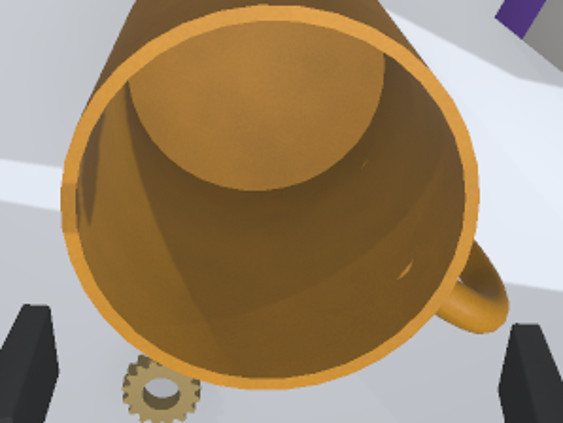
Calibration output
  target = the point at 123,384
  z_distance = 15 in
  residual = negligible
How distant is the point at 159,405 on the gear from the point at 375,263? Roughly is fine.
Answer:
6 in
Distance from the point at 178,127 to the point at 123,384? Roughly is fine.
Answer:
4 in
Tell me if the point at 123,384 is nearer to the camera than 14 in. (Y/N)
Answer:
N
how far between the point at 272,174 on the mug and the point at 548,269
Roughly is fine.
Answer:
5 in
